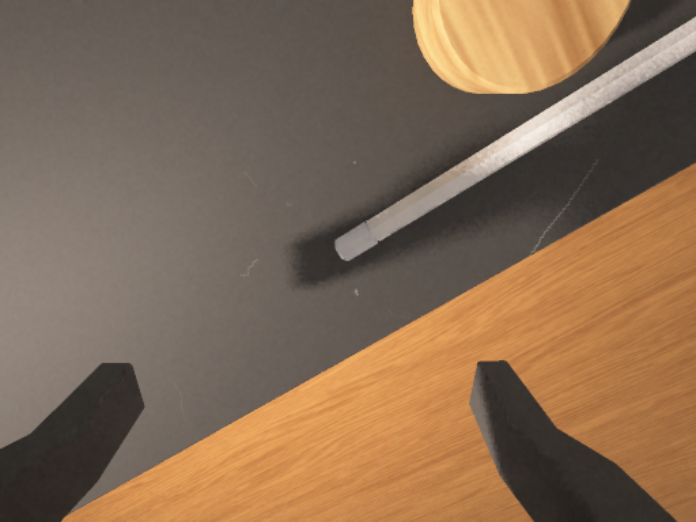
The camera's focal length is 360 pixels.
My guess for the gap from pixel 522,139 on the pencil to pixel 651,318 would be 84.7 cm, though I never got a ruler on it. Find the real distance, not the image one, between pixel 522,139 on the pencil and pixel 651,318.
109.8 cm
